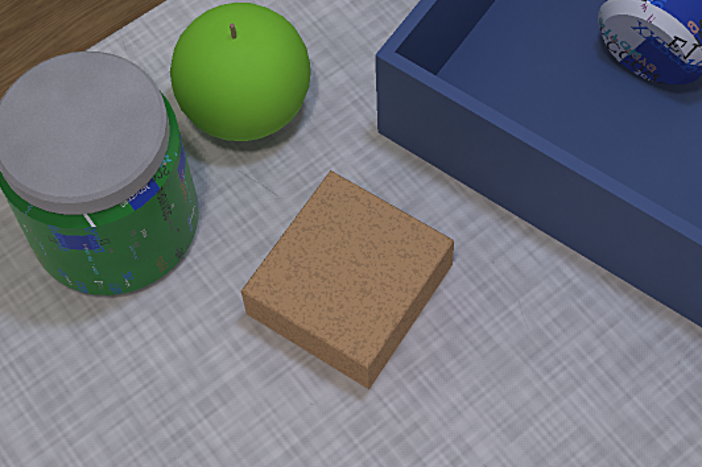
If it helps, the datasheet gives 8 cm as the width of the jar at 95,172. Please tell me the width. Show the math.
True size ≈ 8.0 cm (your figure)
So the width is 8.0 cm.
